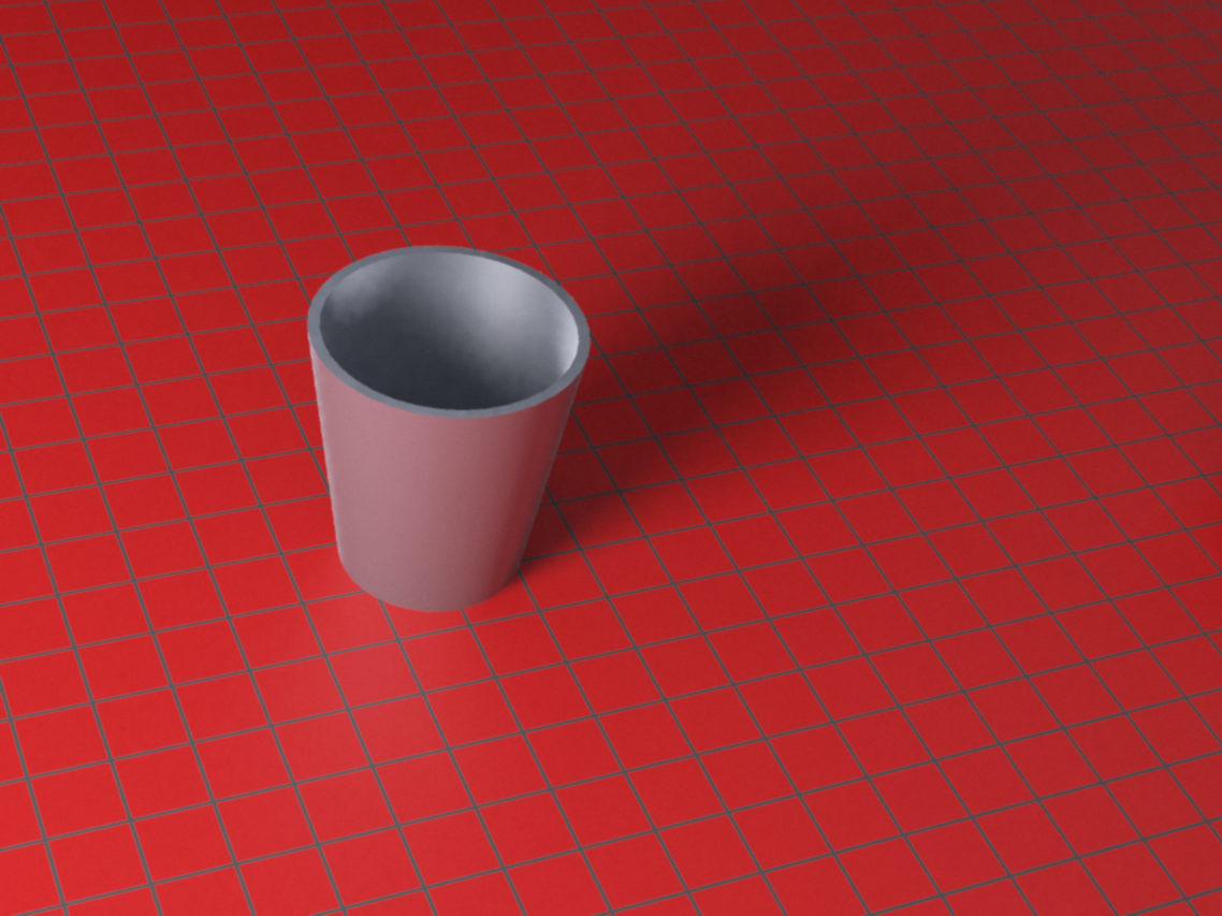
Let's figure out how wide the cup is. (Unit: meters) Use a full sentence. For the cup, the width is 0.063 metres.
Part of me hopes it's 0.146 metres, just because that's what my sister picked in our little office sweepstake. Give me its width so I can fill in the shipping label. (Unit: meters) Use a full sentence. Edge to edge, the cup spans 0.063 metres.
